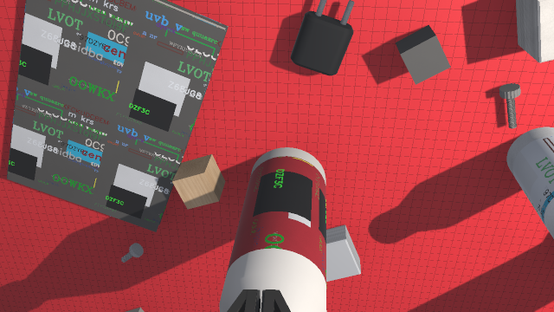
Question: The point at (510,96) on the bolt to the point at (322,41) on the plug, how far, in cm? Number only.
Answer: 14.9

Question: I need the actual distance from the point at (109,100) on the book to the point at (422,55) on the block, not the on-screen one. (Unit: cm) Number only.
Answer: 24.8

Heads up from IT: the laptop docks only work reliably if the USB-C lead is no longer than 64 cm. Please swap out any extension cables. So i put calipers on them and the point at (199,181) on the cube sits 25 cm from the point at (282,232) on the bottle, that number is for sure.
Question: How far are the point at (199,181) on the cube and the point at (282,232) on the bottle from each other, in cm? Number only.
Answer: 25

